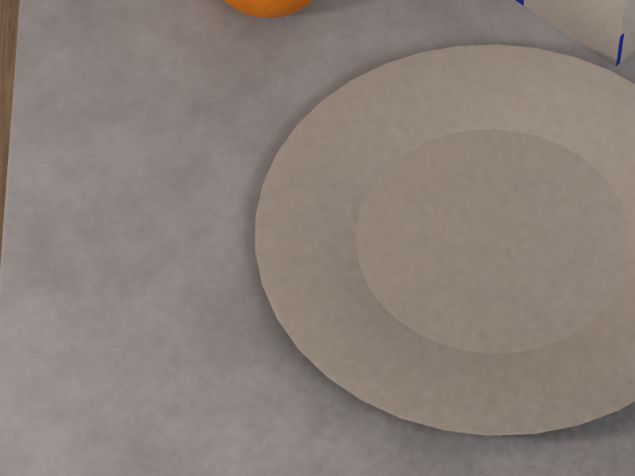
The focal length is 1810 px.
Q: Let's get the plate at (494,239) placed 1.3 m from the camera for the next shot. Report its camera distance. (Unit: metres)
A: 1.025
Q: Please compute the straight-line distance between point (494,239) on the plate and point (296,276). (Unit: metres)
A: 0.116
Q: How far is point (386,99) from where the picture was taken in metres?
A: 1.077
